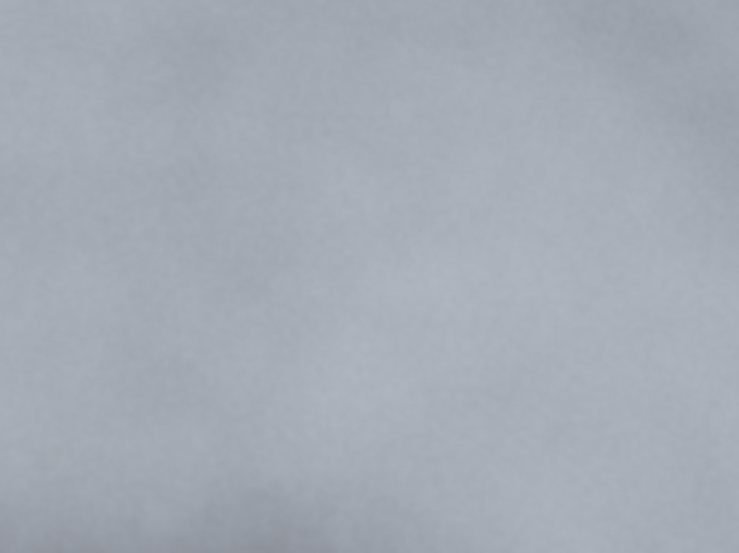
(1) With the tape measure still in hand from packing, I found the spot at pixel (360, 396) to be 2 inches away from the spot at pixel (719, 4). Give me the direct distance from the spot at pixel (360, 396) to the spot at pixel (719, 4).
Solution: 2 inches
